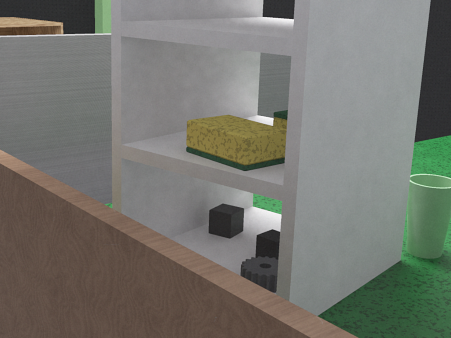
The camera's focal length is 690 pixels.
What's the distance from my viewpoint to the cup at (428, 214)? It's 88.5 centimetres away.
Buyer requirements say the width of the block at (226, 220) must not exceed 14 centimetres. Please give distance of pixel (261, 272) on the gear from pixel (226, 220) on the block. Just about 15.6 centimetres.
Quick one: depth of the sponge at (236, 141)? Roughly 70.6 centimetres from the viewpoint.
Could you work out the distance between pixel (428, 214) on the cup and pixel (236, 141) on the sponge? Looks like 31.9 centimetres.
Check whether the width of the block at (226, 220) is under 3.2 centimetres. no
